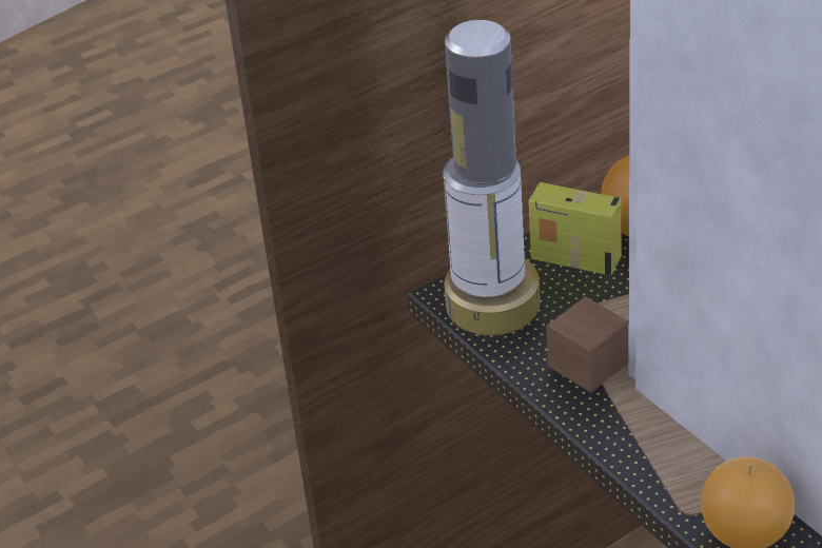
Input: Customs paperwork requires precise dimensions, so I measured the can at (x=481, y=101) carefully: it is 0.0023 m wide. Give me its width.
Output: 0.0023 m can't be right. It looks like about 0.05 m.
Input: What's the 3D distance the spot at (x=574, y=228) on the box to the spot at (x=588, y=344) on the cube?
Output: around 0.16 m
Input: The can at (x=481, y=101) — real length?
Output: around 0.14 m
